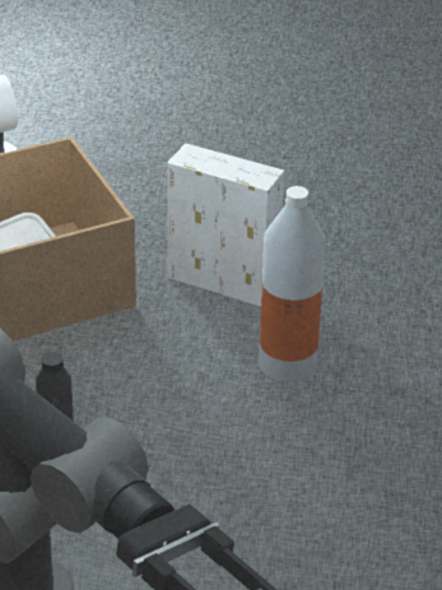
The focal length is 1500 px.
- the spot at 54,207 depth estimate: 2.52 m
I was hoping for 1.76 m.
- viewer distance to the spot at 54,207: 2.52 m
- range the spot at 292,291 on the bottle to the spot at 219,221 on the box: 0.24 m
